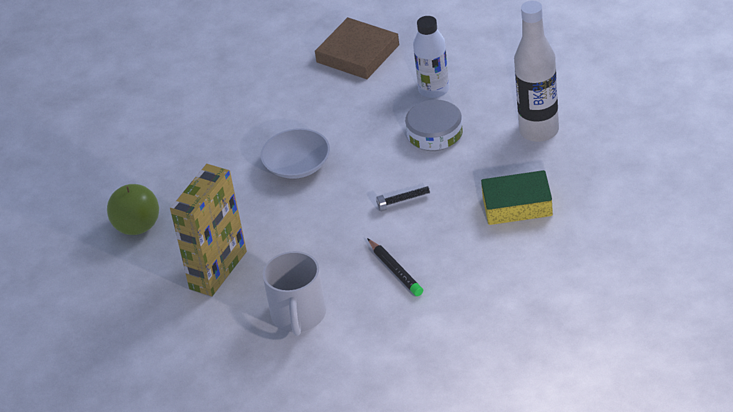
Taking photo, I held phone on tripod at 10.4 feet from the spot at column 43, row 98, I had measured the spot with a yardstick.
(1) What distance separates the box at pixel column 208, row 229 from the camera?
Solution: approximately 9 feet
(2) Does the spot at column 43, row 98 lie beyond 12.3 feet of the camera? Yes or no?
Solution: no
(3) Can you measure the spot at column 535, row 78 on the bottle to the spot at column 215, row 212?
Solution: approximately 1.7 feet
